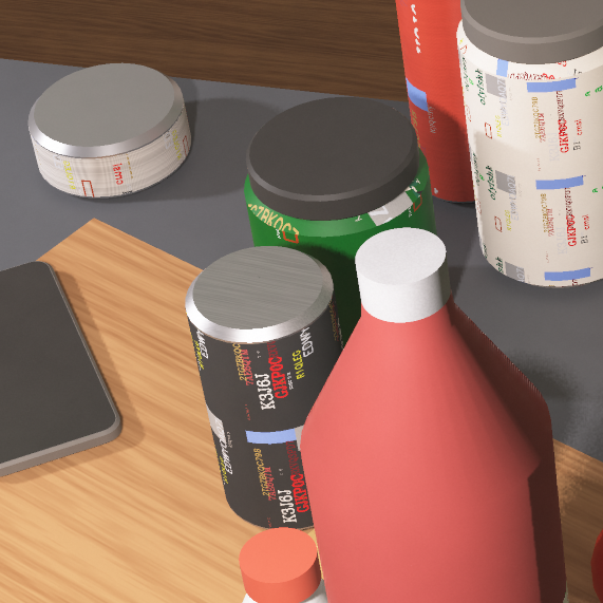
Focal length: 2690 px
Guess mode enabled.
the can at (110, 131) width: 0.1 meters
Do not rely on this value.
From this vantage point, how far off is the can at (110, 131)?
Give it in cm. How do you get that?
Actual size ≈ 8.3 cm
Endpoints: (34, 146), (186, 116)
Size in the image = √((186 − 34)² + (146 − 116)²) = 155 px
Depth = focal length × actual size ÷ size in the image = 2690 × 8.3 ÷ 155 = 144.0 cm
